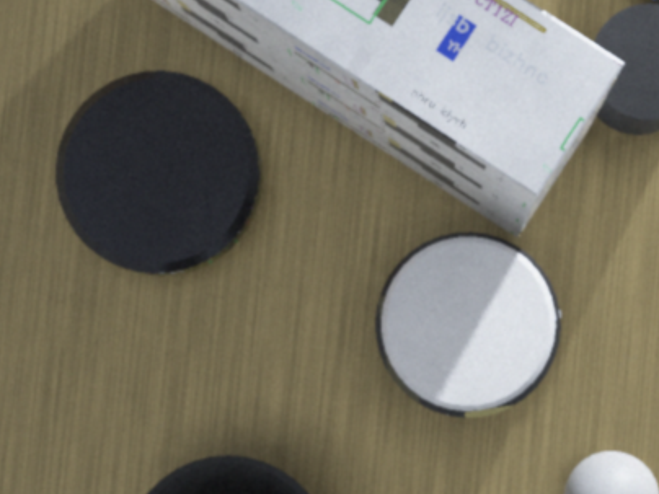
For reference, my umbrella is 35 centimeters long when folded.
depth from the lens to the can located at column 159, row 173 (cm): 127
